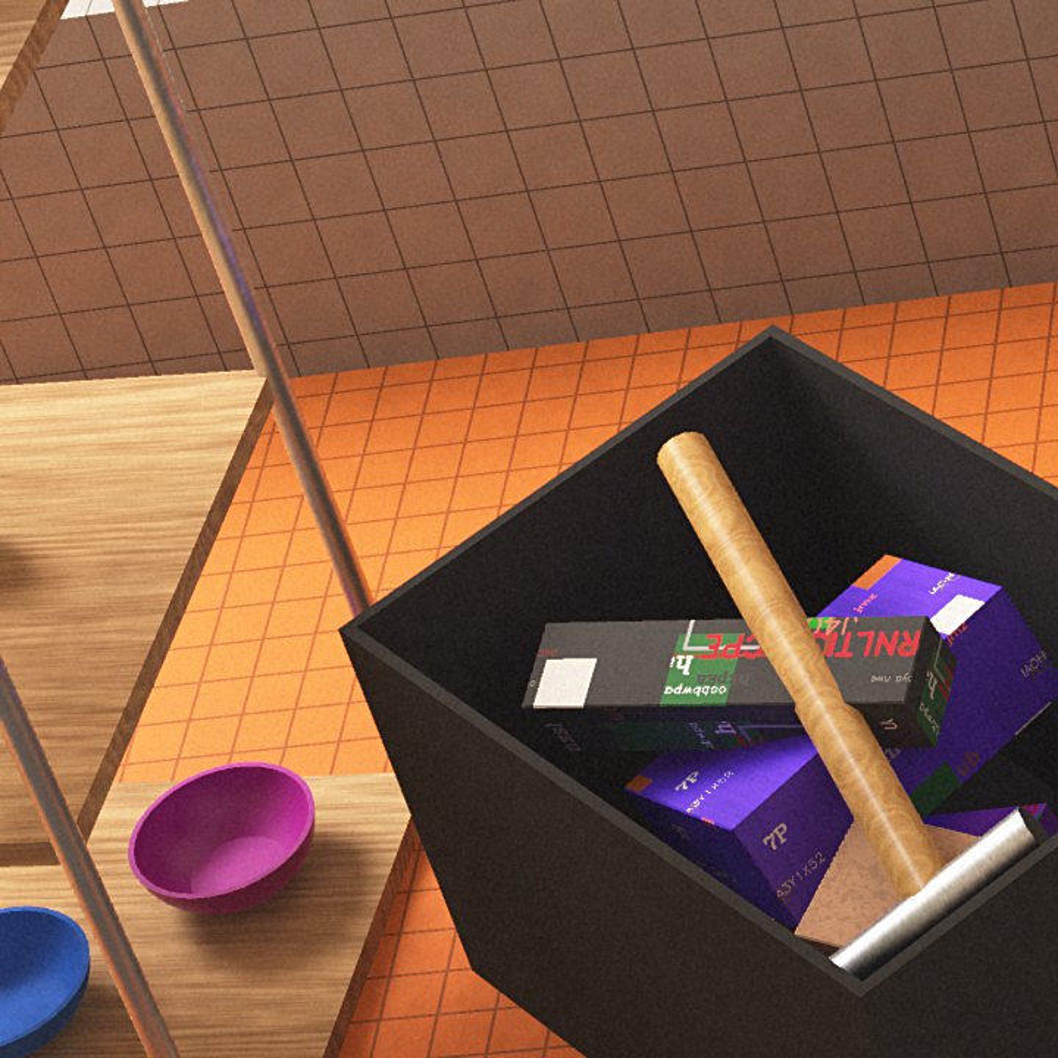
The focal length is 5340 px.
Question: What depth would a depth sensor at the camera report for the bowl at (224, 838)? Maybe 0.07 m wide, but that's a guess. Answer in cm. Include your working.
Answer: True size ≈ 9.3 cm
Endpoints: (140, 882), (312, 796)
Size in the image = √((312 - 140)² + (882 - 796)²) = 192 px
Distance = focal length × true size / size in the image = 5340 × 9.3 / 192 = 258.7 cm
